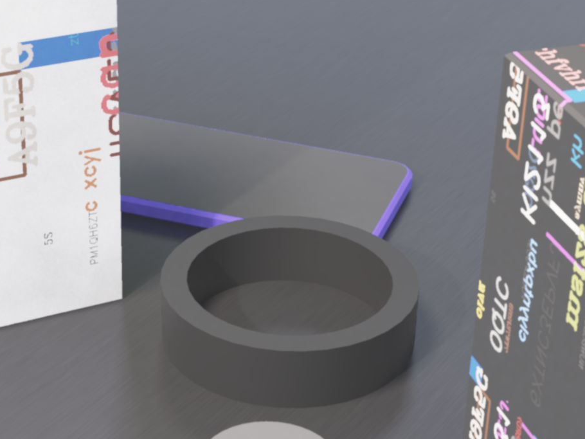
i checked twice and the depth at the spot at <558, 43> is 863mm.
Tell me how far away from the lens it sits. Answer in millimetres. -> 863mm.
